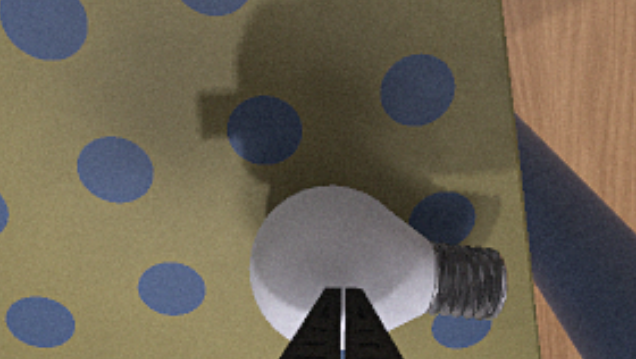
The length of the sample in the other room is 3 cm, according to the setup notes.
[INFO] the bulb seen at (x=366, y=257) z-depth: 17 cm
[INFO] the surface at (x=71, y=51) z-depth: 19 cm
